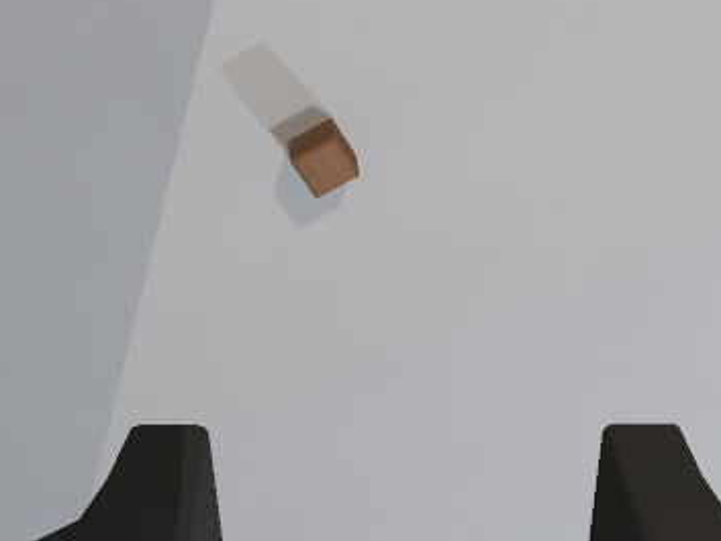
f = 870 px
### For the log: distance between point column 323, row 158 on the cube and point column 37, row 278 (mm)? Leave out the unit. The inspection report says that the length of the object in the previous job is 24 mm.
123

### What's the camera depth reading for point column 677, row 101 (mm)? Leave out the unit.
312

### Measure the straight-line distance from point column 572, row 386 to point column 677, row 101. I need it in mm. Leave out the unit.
141

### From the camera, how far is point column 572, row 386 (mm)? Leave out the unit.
390

